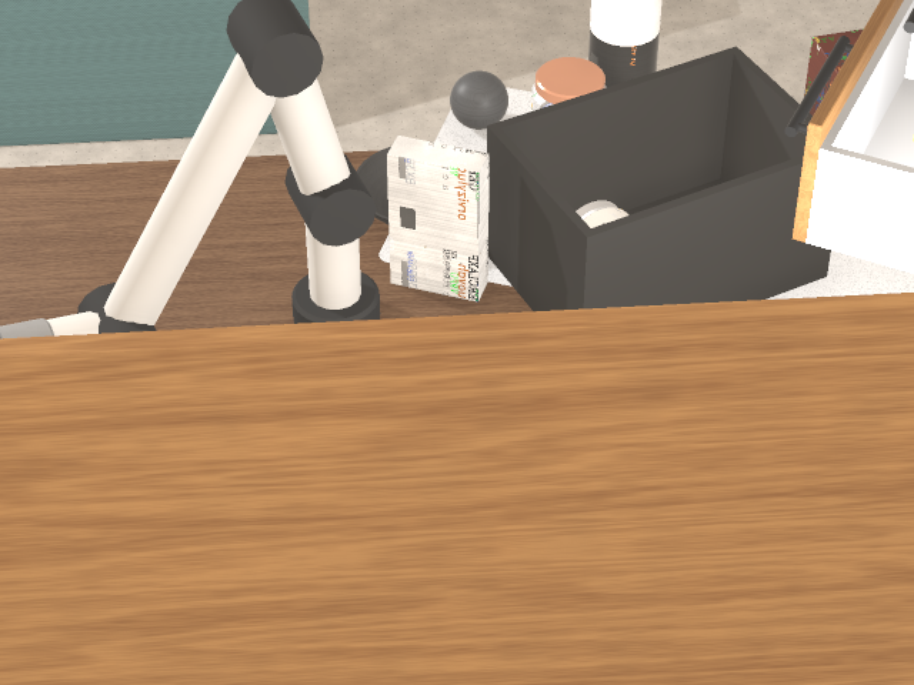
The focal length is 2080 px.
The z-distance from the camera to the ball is 2.33 m.
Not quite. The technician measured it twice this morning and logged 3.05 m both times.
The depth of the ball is 3.05 m.
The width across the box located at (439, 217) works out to 0.13 m.
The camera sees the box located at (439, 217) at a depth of 2.75 m.
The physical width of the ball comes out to 0.08 m.
